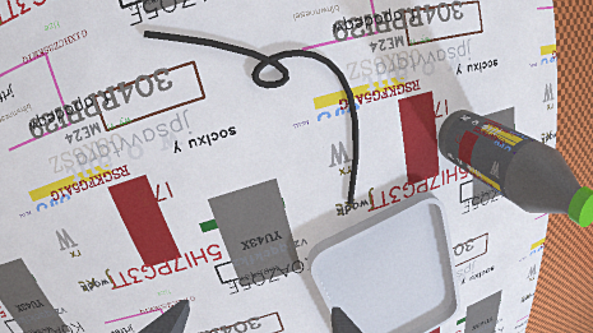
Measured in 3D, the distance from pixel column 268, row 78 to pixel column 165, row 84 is 4 inches.
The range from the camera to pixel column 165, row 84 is 13 inches.
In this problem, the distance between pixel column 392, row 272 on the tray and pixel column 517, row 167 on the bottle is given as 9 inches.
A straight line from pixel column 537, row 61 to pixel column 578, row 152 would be 60 inches long.
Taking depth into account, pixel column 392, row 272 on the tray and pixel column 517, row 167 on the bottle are 9 inches apart.
